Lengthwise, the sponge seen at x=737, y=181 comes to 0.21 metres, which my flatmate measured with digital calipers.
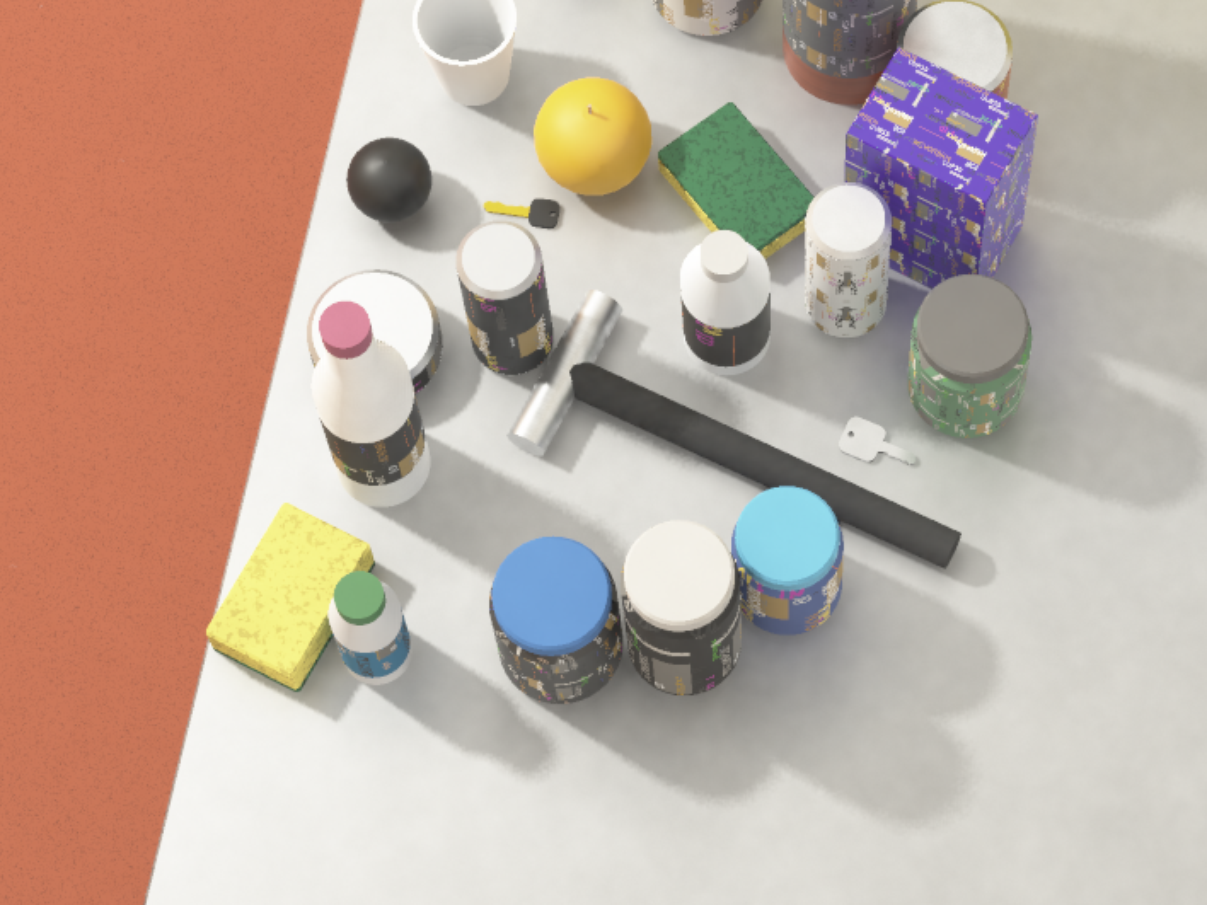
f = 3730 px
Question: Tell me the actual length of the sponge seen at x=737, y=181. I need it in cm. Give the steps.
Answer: Real size = 21.0 cm (your figure)
So the length is 21.0 cm.
